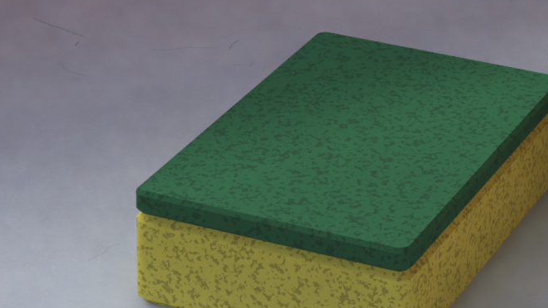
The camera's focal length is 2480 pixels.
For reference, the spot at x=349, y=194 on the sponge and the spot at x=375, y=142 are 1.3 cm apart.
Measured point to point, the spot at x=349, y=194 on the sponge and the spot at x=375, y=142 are 1.3 cm apart.
